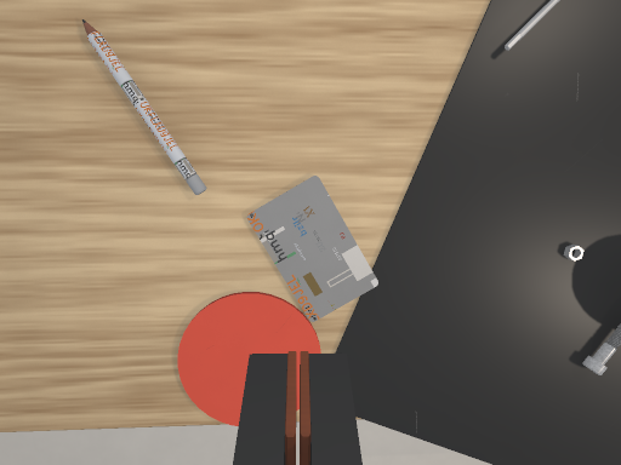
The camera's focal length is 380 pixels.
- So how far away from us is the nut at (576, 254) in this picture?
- Somewhere near 258 mm.
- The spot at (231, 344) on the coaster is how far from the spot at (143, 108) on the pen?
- It's about 161 mm.
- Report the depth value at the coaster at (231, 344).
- The depth is 256 mm.
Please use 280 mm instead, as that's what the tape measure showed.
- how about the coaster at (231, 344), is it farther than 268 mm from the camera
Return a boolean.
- True
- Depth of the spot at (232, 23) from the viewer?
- The camera is 252 mm from the spot at (232, 23).
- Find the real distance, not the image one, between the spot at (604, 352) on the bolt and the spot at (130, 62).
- It comes to 404 mm.
